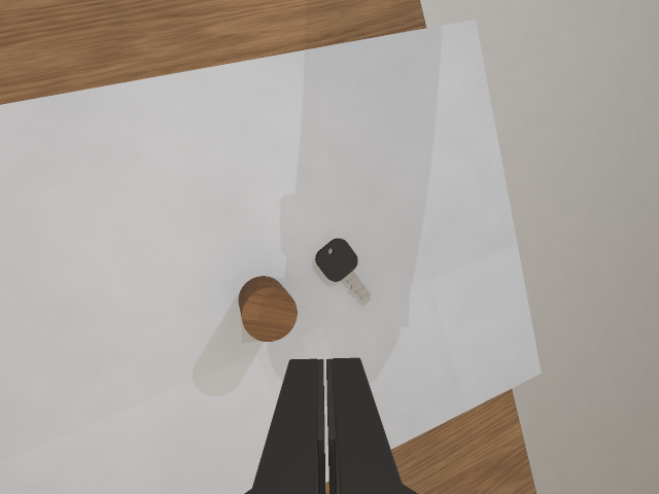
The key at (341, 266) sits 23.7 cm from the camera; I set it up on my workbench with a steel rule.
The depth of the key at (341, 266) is 23.7 cm.
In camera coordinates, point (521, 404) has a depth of 121.2 cm.
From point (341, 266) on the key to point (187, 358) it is 11 cm.
